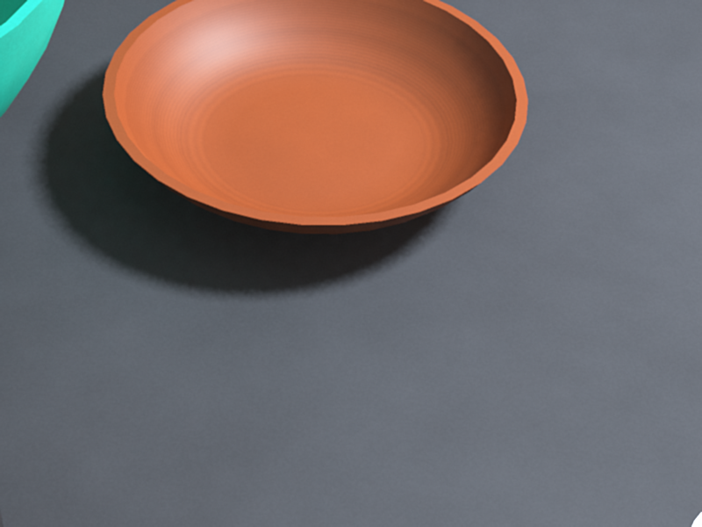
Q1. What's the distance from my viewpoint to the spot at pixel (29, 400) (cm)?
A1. 35.2cm

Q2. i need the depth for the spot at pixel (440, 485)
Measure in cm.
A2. 33.9cm

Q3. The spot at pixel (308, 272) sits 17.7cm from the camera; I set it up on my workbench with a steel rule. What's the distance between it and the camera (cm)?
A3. 17.7cm

